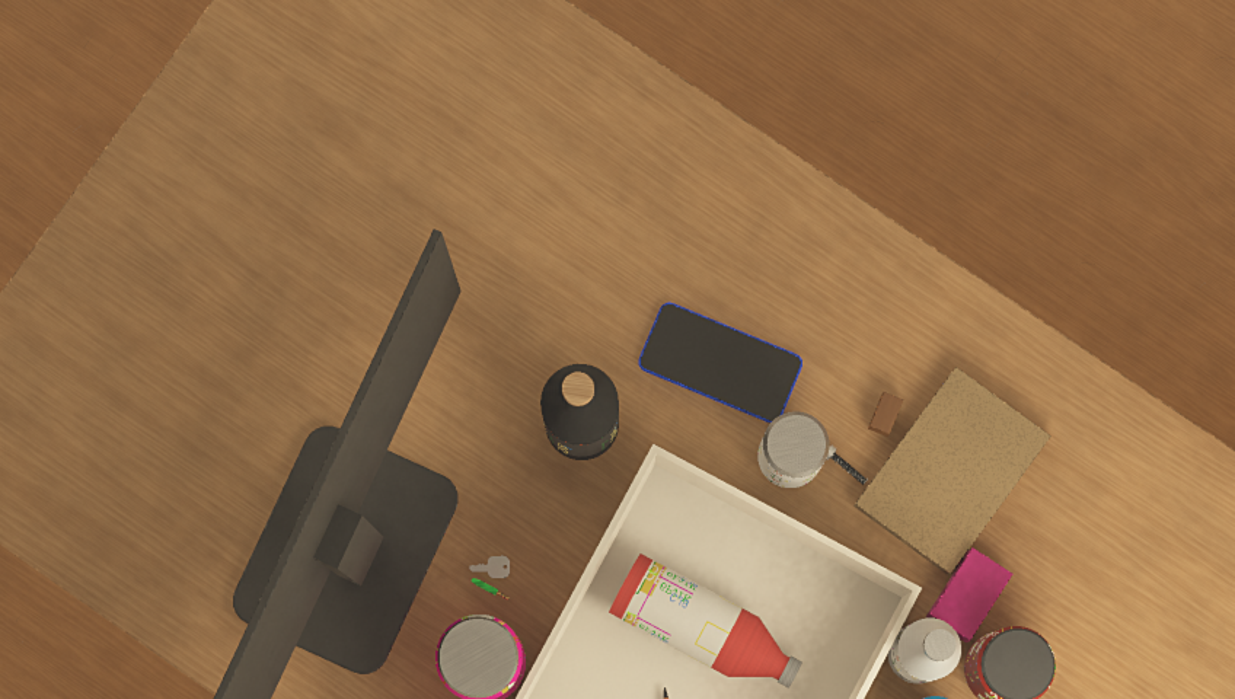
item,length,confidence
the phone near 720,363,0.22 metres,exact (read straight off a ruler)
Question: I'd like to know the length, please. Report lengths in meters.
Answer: 0.22

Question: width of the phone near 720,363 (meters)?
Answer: 0.11

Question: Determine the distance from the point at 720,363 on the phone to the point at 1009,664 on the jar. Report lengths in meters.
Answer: 0.61

